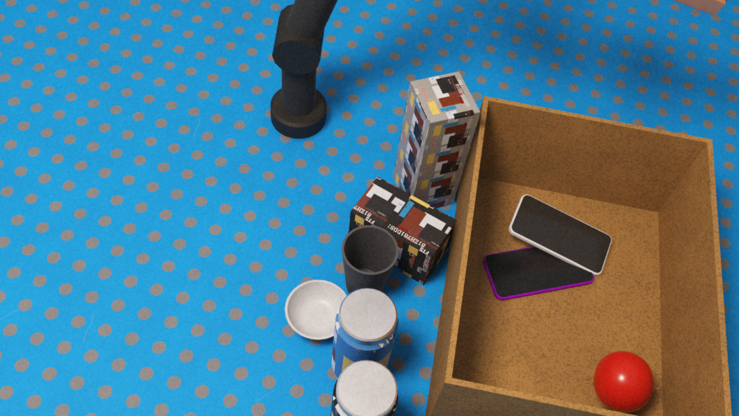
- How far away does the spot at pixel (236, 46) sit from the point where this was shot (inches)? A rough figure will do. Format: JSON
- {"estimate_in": 51}
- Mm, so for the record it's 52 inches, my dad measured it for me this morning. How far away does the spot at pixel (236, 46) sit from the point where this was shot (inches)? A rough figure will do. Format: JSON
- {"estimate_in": 52}
